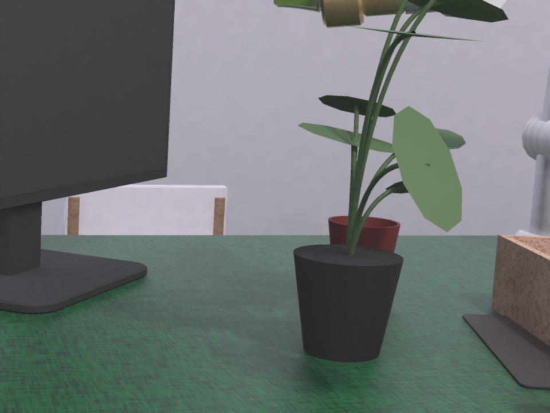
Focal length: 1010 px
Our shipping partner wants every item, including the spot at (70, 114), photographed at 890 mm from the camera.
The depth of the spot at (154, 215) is 2556 mm.
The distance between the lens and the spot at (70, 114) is 1036 mm.
